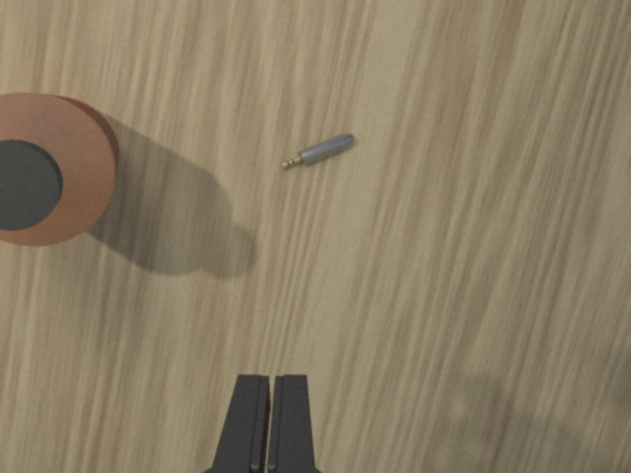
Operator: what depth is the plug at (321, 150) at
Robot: 0.361 metres.
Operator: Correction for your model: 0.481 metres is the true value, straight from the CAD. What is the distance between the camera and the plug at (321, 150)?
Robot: 0.481 metres.
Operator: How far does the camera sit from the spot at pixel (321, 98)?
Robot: 0.484 metres.
